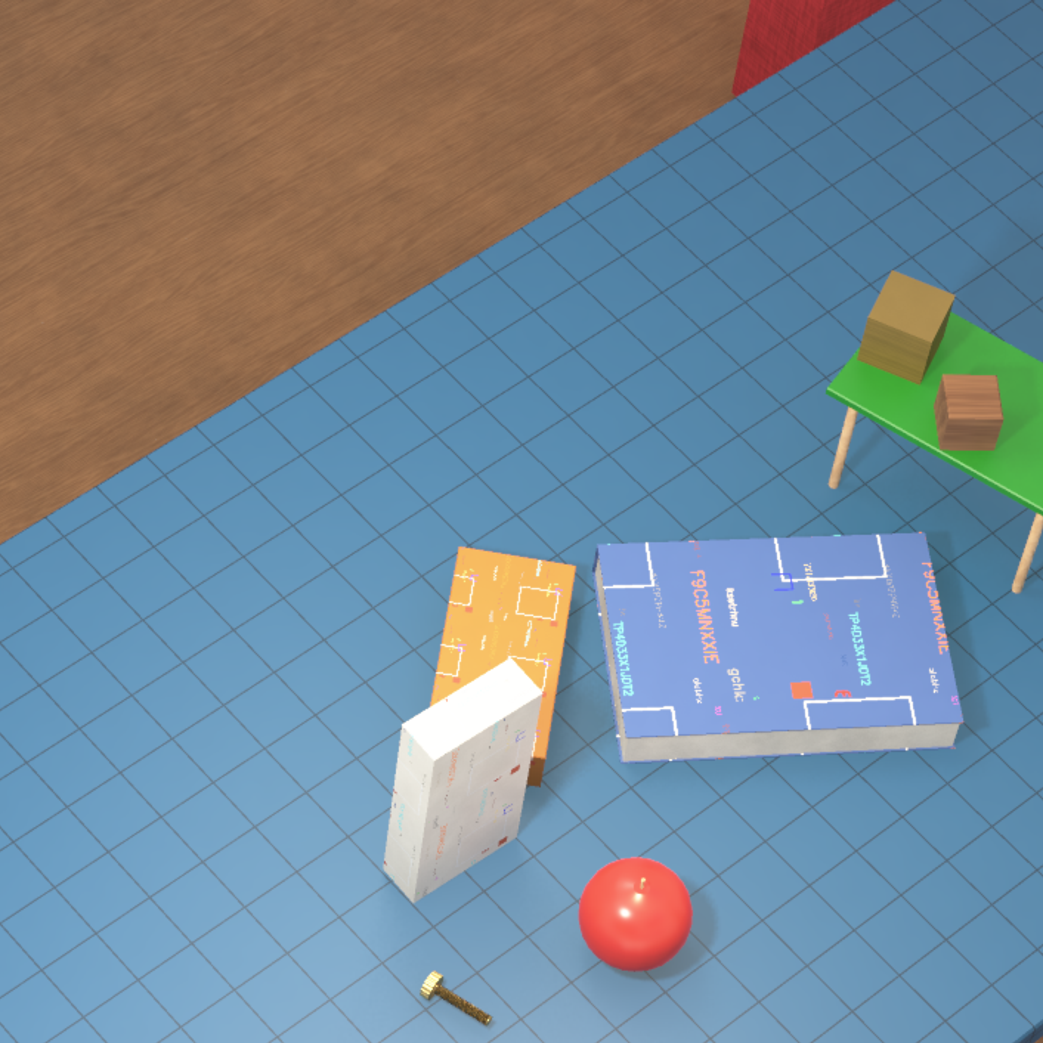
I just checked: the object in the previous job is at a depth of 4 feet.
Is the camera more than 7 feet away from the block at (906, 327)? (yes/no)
yes
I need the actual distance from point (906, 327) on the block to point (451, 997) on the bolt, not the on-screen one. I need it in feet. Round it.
2 feet
